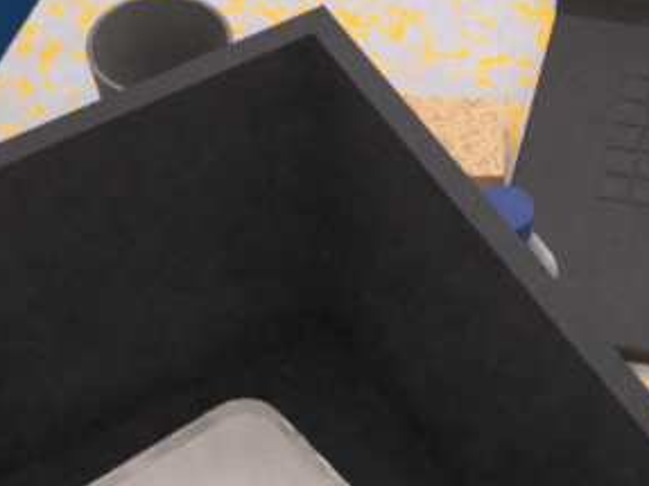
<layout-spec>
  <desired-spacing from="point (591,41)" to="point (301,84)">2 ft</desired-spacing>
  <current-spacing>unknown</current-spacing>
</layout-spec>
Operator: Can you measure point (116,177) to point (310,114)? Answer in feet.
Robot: 0.3 ft
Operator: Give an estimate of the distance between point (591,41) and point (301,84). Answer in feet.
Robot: 1 ft
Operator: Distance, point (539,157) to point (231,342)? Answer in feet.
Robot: 0.7 ft
